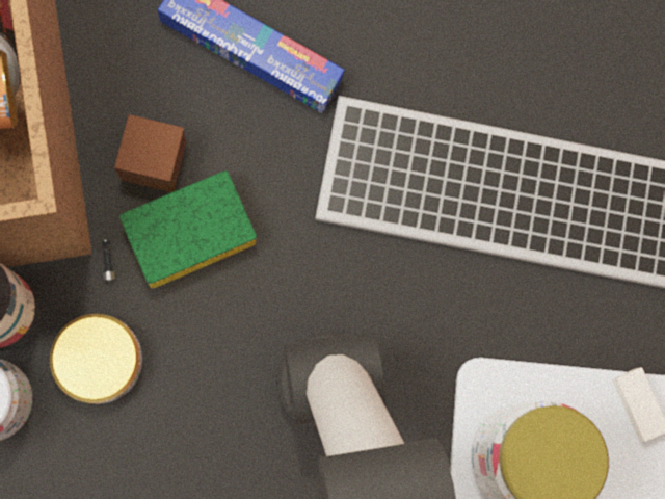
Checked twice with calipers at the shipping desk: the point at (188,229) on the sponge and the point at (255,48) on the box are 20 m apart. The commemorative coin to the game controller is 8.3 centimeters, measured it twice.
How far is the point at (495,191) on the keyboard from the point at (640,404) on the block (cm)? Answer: 32.1 centimeters or so.
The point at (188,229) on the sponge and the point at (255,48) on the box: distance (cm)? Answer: 20 m can't be right. It looks like about 19.7 centimeters.
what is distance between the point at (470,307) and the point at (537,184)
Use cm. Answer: Estimated: 14.4 centimeters.
